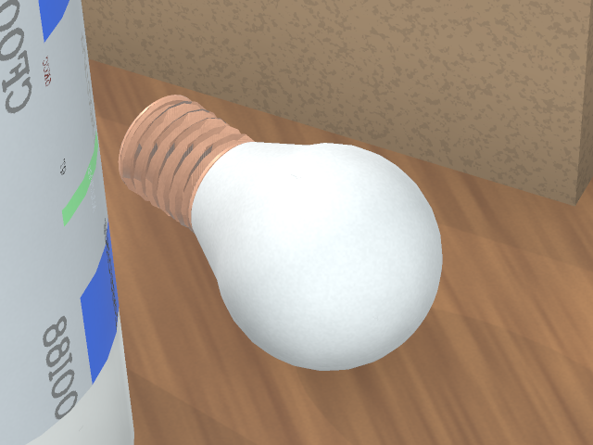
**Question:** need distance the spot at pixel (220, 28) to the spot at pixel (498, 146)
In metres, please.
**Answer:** 0.076 m

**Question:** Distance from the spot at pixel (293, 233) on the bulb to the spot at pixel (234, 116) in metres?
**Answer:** 0.103 m

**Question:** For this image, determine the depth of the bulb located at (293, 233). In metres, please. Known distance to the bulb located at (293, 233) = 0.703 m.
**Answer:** 0.703 m

